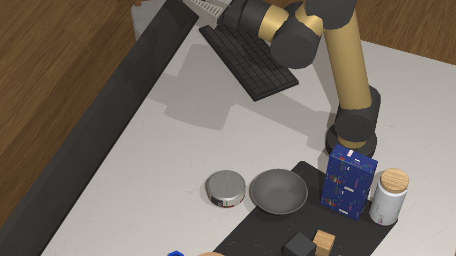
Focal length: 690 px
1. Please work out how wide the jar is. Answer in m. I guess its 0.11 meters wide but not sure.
0.06
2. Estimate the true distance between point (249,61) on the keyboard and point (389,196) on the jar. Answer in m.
0.58
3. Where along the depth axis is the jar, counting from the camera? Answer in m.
1.4
